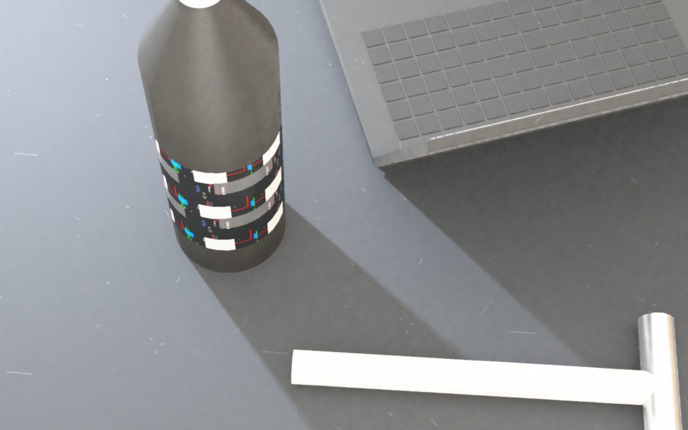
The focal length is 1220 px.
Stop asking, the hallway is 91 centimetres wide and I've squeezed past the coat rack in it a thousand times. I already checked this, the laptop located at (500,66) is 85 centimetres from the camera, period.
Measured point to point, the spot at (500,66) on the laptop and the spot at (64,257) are 32.4 centimetres apart.
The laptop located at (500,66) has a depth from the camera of 85 centimetres.
